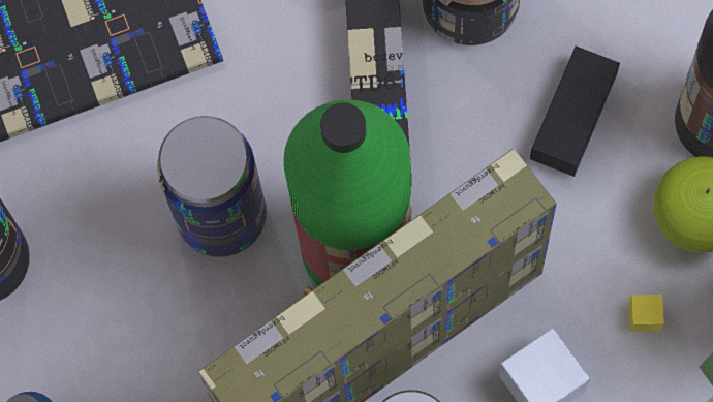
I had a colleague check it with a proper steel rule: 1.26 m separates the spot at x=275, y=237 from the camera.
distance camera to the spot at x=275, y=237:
1.26 m
